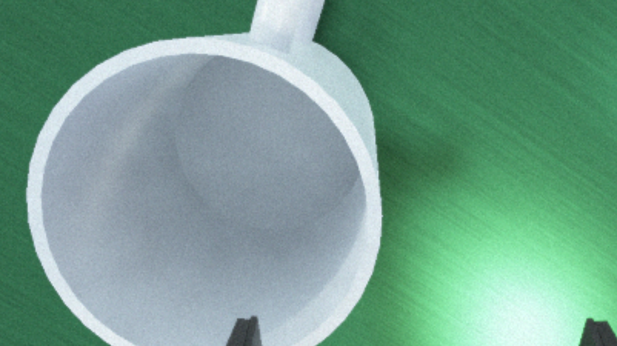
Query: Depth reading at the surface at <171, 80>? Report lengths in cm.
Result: 20.7
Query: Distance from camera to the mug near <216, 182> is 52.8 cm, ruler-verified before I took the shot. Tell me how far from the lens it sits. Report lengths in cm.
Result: 52.8
